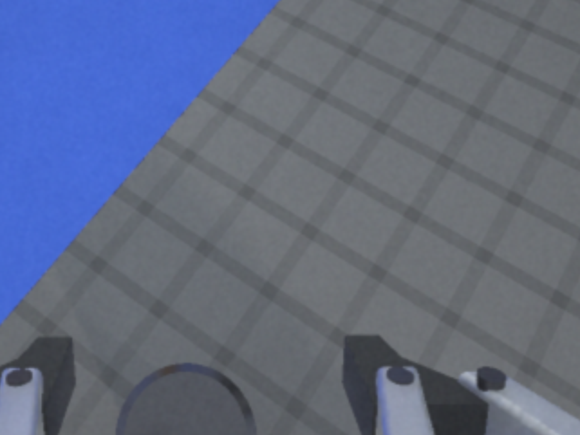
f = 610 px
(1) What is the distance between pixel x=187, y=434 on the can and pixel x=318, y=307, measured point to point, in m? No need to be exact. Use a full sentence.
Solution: In the real scene, pixel x=187, y=434 on the can and pixel x=318, y=307 are separated by 0.18 m, point to point.
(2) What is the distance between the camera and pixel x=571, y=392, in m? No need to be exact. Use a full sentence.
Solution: Relative to the camera, pixel x=571, y=392 sits at a depth of 0.39 m.
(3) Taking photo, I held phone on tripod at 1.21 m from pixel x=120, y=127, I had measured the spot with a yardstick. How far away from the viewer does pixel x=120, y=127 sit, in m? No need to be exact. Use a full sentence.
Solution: The depth of pixel x=120, y=127 is 1.21 m.
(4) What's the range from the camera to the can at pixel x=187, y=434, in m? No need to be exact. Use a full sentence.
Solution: The z-distance from the camera to the can at pixel x=187, y=434 is 0.23 m.
